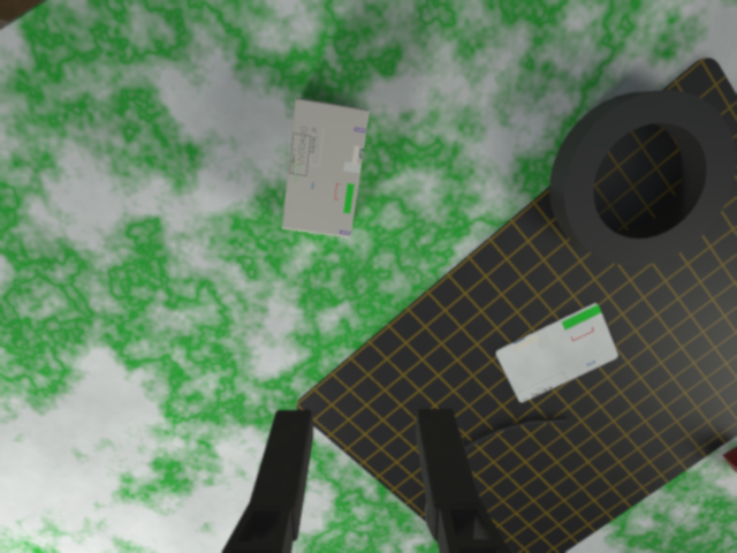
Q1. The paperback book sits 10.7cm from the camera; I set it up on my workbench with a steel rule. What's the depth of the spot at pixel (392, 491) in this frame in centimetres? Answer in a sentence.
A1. The range from the camera to the spot at pixel (392, 491) is 42.4cm.

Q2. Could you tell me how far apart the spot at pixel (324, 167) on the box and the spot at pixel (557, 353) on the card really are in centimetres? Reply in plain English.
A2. Straight-line distance, the spot at pixel (324, 167) on the box to the spot at pixel (557, 353) on the card: 23.5cm.

